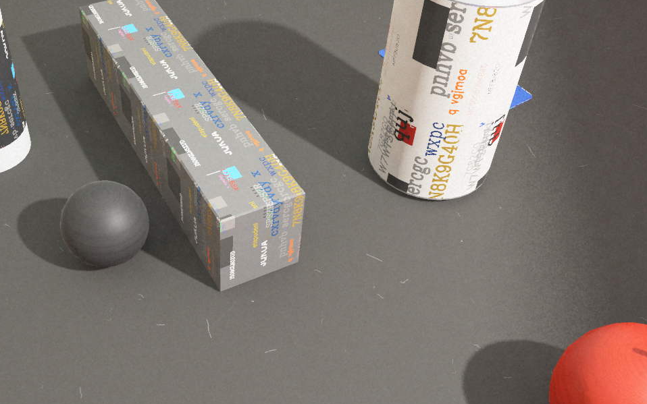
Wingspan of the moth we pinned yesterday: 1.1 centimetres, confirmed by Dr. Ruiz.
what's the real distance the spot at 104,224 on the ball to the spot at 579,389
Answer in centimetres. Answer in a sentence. I get 20.3 centimetres.
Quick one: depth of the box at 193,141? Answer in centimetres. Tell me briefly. Depth: 36.3 centimetres.
